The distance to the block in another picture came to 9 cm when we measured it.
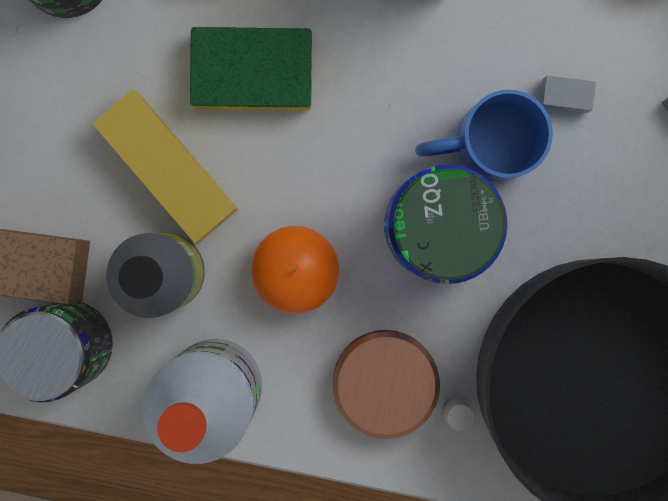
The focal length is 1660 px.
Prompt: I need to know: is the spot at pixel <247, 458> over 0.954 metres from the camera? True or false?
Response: true

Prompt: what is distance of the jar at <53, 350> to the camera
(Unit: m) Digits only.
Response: 1.198

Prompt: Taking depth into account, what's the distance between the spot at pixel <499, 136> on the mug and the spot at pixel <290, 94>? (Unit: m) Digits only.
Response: 0.174

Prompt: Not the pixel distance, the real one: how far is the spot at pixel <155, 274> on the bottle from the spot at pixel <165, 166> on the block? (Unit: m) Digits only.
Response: 0.163

